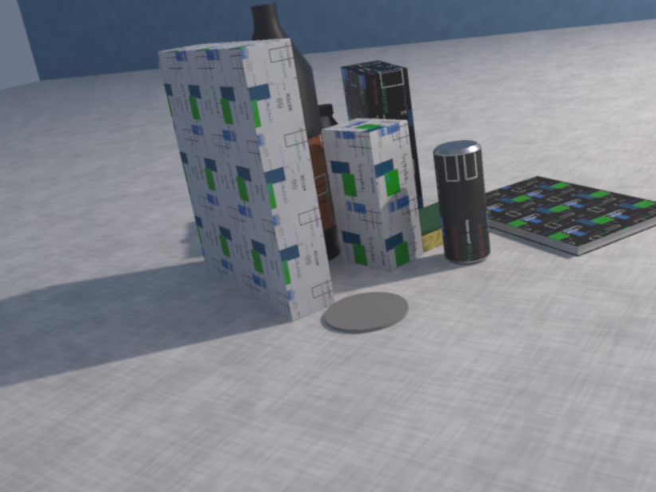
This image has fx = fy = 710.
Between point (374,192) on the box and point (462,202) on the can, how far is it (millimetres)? 98
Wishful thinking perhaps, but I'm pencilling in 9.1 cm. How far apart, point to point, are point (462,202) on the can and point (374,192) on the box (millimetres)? 98
